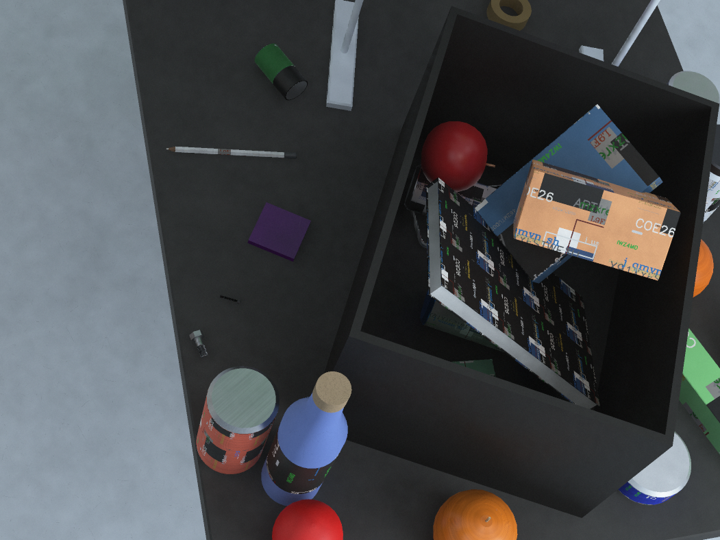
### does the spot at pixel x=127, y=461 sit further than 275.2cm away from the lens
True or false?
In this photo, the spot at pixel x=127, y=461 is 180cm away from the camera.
false

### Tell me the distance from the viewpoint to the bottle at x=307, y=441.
100cm from the camera.

